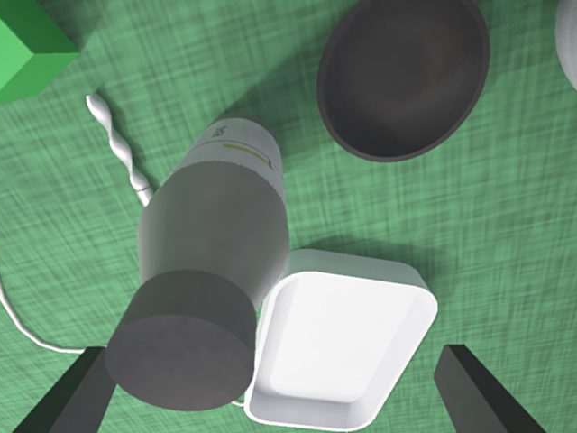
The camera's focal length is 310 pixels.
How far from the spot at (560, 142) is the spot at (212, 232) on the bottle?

22 cm

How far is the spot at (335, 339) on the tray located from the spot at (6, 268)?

25.9 cm

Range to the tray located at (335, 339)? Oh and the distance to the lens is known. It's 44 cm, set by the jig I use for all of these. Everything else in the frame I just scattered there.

44 cm

